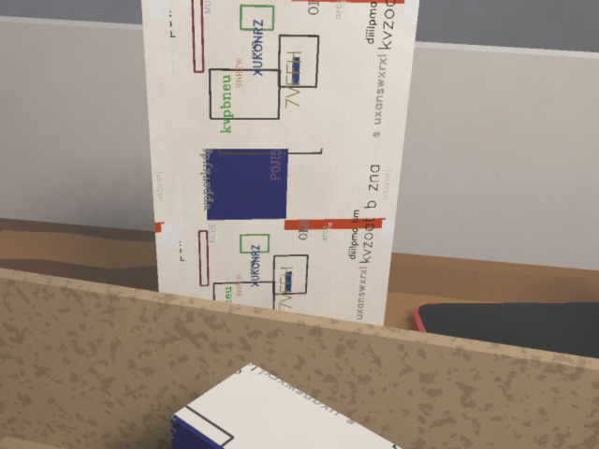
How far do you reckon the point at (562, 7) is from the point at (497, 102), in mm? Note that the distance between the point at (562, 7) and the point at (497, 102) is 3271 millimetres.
3271 millimetres
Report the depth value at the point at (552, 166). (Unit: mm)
496 millimetres
